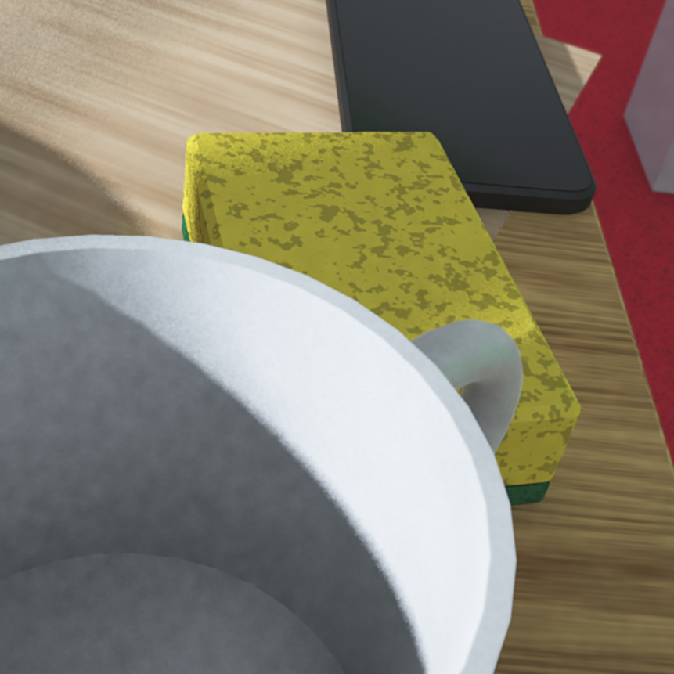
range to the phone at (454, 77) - 34.5 centimeters
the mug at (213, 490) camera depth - 18.7 centimeters
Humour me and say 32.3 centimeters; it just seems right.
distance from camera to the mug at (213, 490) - 18.7 centimeters
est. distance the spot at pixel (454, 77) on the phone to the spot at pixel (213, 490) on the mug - 20.2 centimeters
